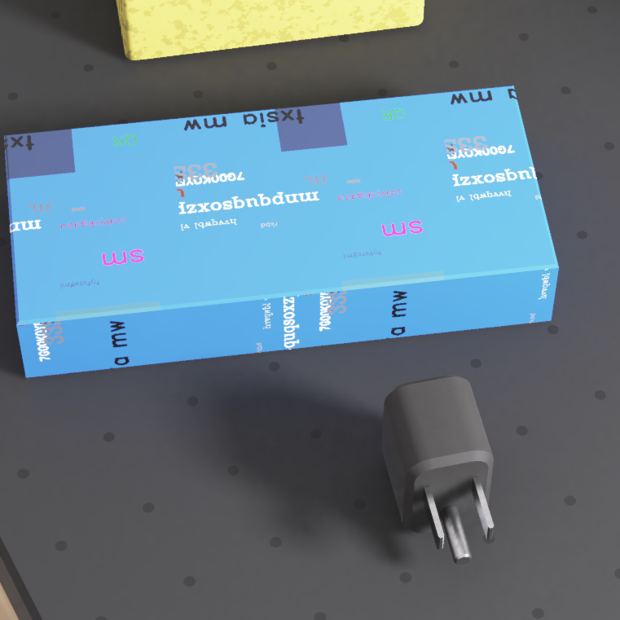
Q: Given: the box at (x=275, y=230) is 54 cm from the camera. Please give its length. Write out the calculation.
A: Distance = 54.0 cm (your figure)
Endpoints: (12, 256), (541, 201)
Size in pixels = sqrt((541 - 12)^2 + (256 - 201)^2) = 532 px
Focal length: about 2240 px
True size = distance * size in pixels / focal length = 54.0 * 532 / 2240 = 12.8 cm
